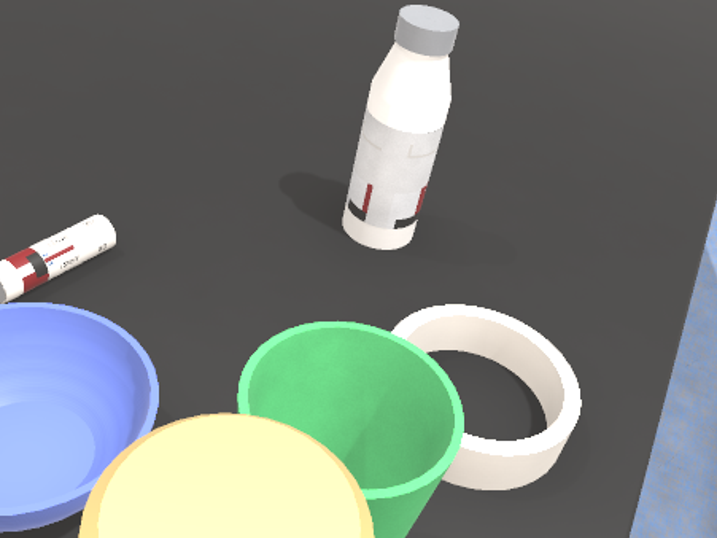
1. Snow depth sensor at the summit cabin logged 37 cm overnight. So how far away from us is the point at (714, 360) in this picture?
Around 160.6 cm
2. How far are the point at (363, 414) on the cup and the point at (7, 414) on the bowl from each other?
Around 15 cm
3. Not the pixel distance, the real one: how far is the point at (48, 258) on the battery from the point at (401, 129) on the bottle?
Around 18.4 cm
